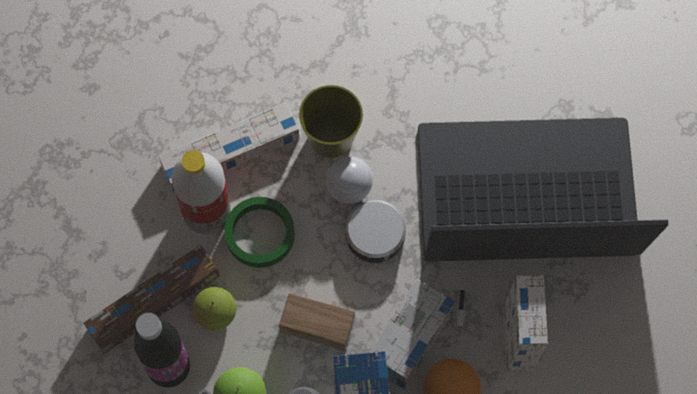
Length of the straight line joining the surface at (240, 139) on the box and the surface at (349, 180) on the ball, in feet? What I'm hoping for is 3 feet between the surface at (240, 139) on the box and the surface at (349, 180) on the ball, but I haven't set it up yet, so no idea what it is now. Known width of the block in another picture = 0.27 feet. about 0.6 feet
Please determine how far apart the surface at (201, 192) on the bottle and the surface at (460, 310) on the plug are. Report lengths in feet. about 1.3 feet
